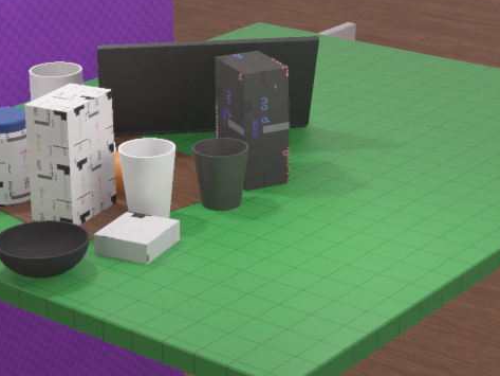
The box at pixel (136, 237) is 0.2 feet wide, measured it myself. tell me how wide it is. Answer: 0.2 feet
